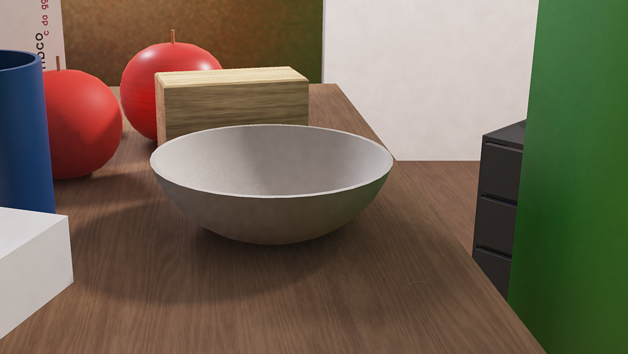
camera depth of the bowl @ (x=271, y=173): 51.8 cm.
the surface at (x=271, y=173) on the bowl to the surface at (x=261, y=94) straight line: 5.4 cm.
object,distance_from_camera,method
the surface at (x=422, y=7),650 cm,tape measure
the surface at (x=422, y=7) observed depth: 650 cm.
